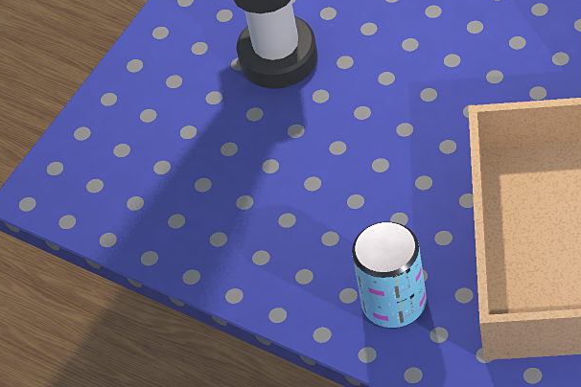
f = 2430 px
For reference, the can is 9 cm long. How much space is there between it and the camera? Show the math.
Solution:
Real span ≈ 9.0 cm (given)
Endpoints: (380, 222), (398, 327)
Span in the image = √((398 − 380)² + (327 − 222)²) = 107 px
Depth = focal length × real span ÷ span in the image = 2430 × 9.0 ÷ 107 = 204.4 cm
